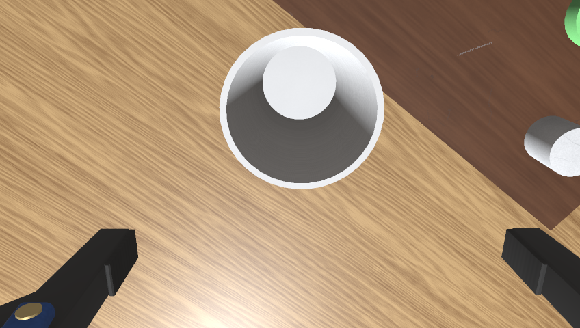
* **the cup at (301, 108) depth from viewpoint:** 26.7 cm
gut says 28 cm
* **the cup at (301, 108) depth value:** 26.7 cm
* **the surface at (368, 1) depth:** 24.9 cm
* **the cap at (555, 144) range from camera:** 24.7 cm
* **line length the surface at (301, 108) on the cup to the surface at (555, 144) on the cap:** 14.9 cm
